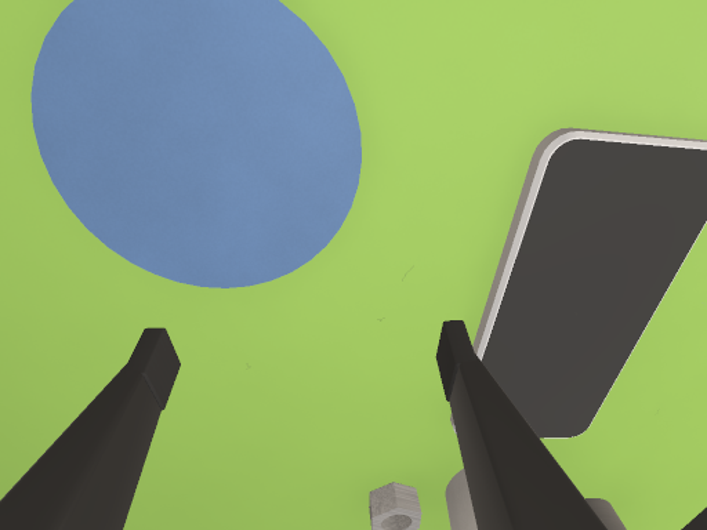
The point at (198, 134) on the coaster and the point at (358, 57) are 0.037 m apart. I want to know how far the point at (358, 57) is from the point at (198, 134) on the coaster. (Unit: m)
0.037
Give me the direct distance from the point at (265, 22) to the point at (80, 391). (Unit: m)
0.115
